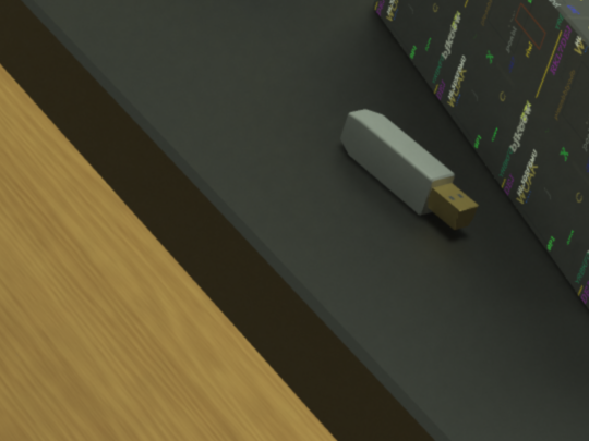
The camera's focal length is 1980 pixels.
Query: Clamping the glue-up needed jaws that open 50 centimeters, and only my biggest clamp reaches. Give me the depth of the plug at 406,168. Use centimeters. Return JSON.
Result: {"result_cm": 57.5}
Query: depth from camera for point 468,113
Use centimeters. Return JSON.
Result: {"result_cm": 61.8}
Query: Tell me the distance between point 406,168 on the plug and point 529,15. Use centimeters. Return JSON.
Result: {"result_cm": 6}
